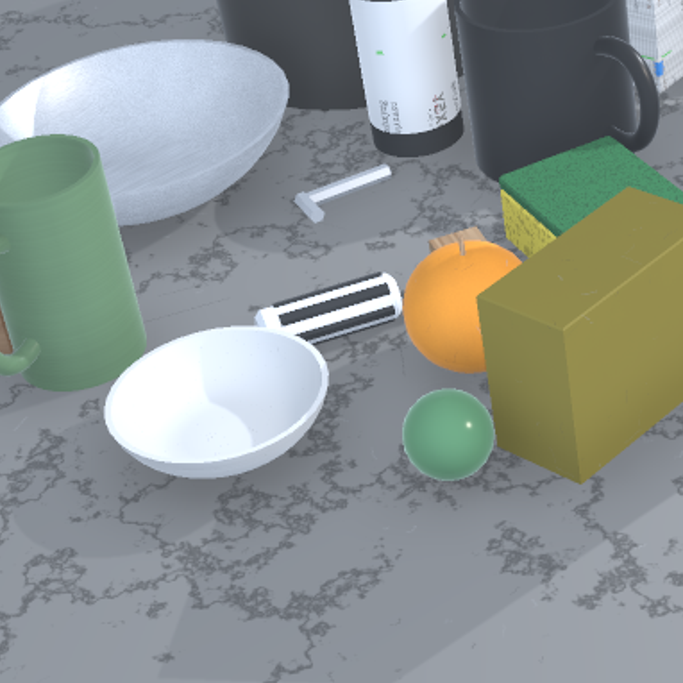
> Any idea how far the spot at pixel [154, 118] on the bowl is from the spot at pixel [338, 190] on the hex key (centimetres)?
14.8 cm.
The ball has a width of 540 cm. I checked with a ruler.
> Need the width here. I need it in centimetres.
I think there's been a mix-up: it looks like 3.8 cm, not 540 cm.
